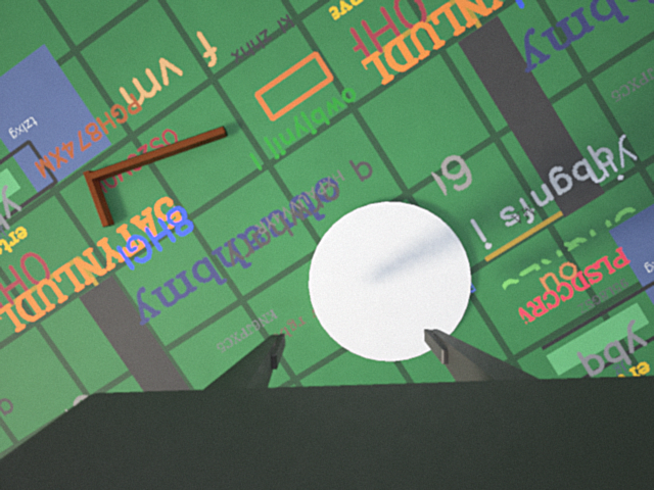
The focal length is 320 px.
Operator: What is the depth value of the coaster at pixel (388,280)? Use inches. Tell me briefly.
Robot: Estimated at 7.2 inches.
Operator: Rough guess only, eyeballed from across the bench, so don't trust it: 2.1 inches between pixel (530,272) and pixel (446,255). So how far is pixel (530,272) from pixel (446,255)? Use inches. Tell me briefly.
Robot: 2 inches or so.
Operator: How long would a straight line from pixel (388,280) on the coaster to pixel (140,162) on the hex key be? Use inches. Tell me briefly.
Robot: ~6.1 inches
